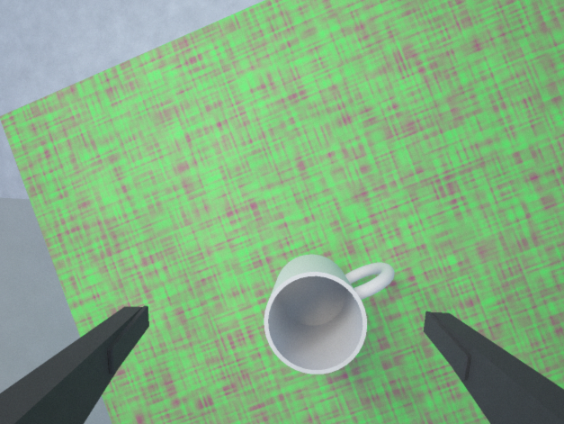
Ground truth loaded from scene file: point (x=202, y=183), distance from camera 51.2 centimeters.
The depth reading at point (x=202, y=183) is 51.2 centimeters.
